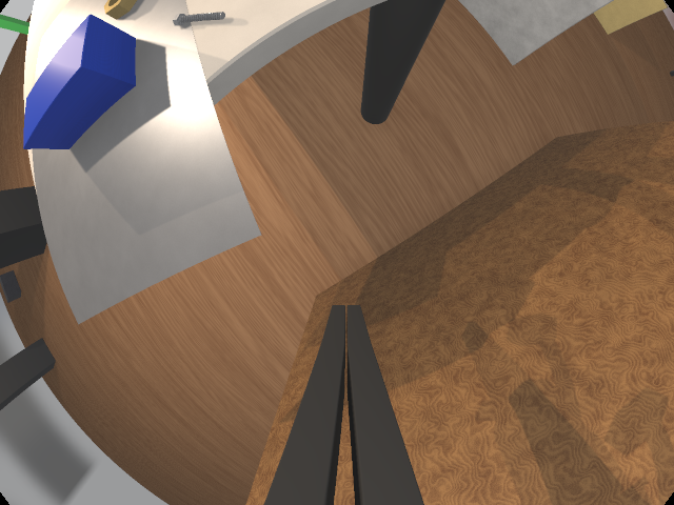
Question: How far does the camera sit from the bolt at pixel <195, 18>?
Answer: 0.102 meters

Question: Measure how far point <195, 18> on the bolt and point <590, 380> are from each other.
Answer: 0.404 meters

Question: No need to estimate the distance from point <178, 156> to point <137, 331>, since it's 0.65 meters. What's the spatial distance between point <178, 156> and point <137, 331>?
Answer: 0.65 meters

